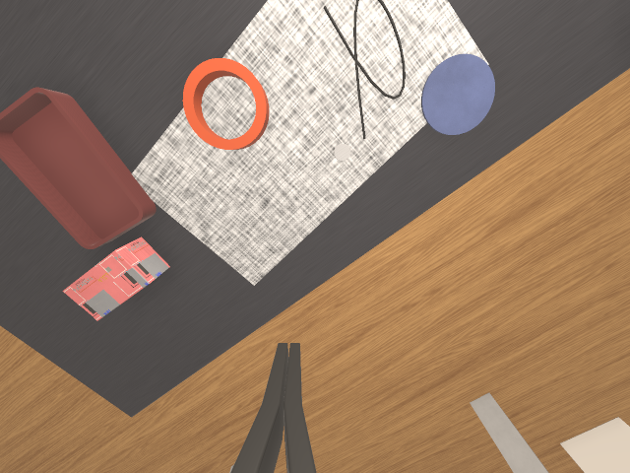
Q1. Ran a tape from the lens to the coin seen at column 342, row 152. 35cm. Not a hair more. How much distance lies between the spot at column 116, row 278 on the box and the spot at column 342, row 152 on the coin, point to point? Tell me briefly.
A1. It comes to 35.2cm.

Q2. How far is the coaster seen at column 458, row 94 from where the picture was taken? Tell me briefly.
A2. Depth: 32.8cm.

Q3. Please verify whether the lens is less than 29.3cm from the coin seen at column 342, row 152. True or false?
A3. false

